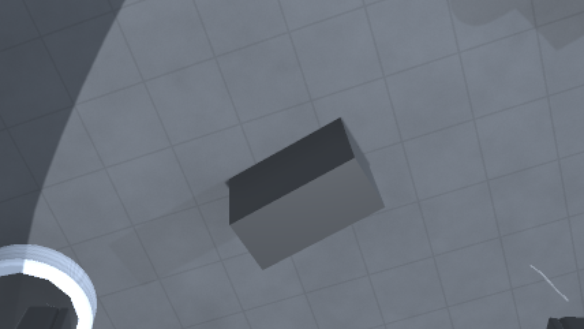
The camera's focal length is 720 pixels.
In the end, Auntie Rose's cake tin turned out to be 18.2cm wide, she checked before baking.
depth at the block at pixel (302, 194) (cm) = 40.1
